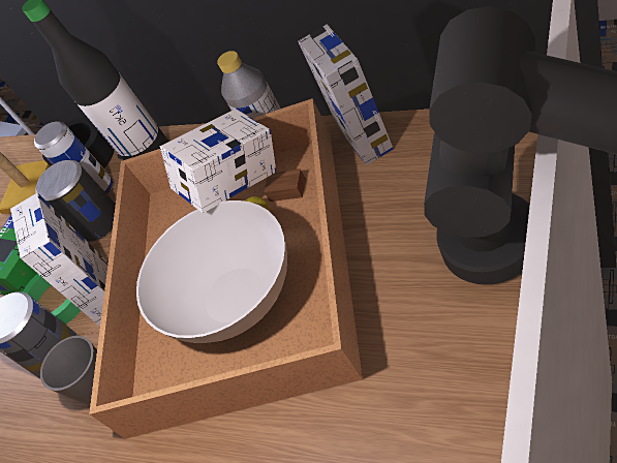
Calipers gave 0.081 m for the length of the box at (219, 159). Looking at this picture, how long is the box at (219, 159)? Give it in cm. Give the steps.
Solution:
True size ~ 8.1 cm (your figure)
There's nothing to calculate: the length is 8.1 cm.
